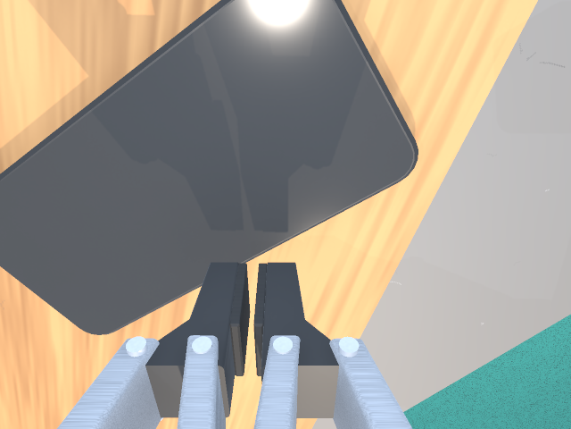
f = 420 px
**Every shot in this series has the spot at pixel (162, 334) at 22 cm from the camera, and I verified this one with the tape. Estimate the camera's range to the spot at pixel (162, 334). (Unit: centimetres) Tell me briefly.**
The depth is 22 cm.

